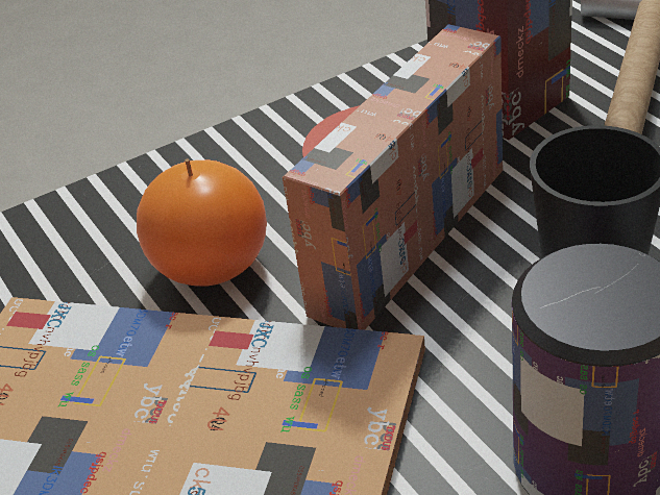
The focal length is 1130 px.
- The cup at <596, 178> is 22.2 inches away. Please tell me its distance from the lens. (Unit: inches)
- 22.2 inches.
